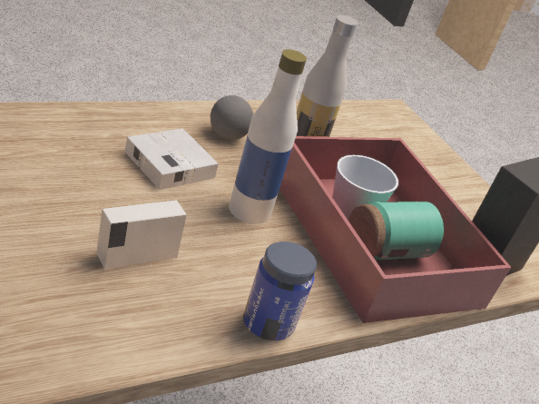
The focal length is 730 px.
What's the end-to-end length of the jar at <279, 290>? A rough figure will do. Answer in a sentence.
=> It measures roughly 0.11 m.
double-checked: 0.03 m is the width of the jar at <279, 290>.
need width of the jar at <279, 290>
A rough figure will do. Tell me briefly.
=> 0.03 m
